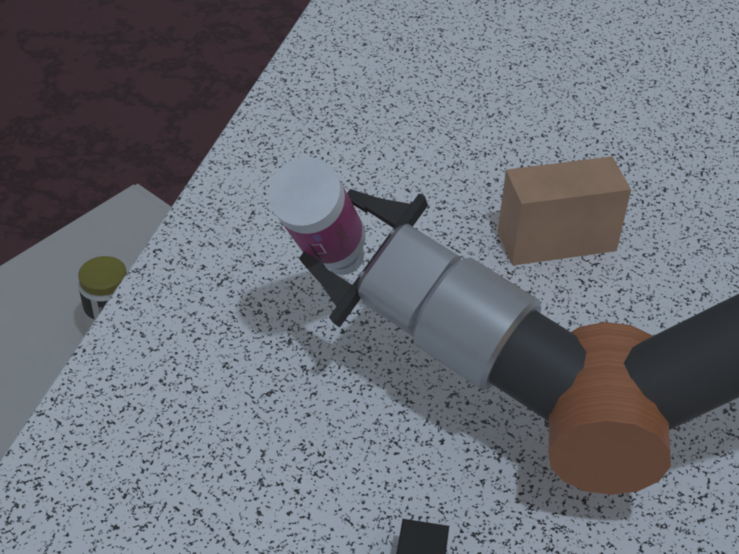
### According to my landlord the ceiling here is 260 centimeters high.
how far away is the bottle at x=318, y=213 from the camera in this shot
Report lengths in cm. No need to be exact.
Approx. 73 centimeters

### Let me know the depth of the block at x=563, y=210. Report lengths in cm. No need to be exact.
Approx. 89 centimeters

